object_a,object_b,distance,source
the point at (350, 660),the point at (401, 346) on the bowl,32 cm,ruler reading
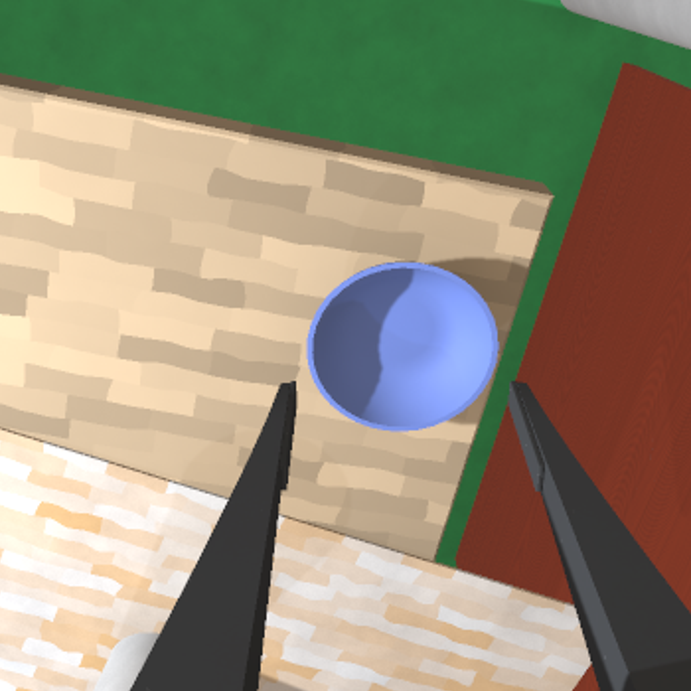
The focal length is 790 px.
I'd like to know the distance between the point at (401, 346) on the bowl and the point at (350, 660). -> 32 cm
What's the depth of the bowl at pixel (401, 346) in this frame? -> 58.6 cm
